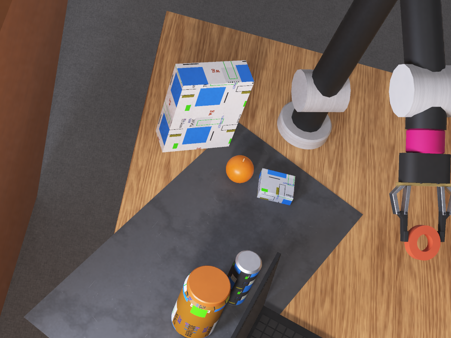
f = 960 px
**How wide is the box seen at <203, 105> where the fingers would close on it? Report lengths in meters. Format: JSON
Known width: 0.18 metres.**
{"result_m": 0.18}

